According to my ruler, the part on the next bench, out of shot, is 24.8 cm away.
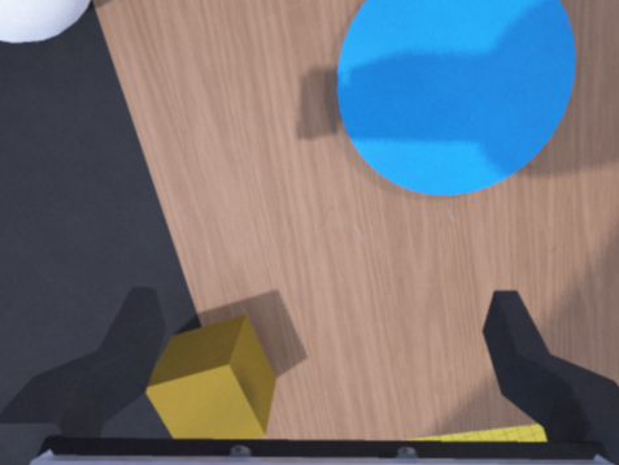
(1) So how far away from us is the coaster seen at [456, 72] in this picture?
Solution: 21.1 cm
